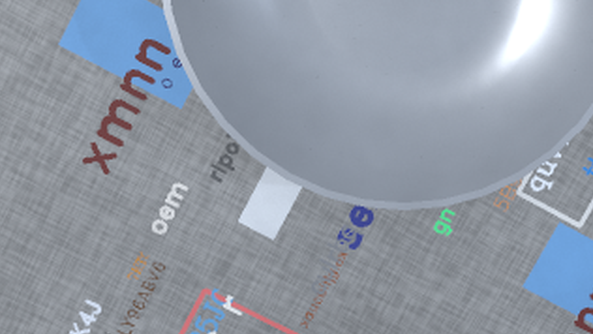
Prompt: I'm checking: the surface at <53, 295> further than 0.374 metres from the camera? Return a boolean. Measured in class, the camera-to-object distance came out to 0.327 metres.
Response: False

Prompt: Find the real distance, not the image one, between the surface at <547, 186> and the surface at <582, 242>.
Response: About 0.026 metres

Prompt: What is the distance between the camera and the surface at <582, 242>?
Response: About 0.31 metres

